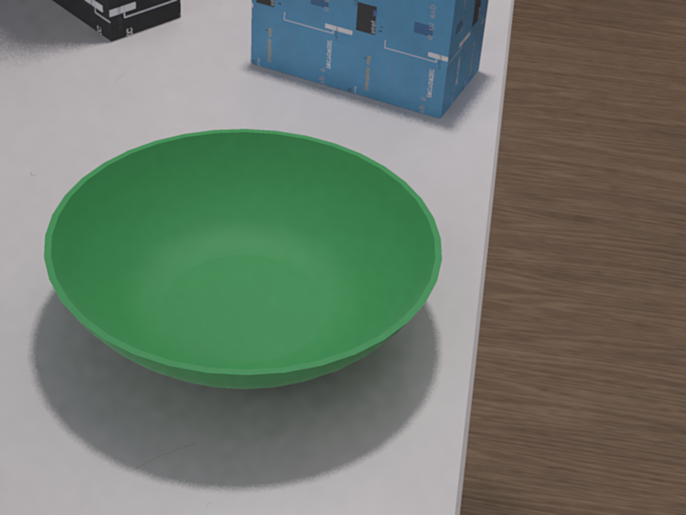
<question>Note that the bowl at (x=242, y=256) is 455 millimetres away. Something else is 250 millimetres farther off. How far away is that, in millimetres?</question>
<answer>705 millimetres</answer>
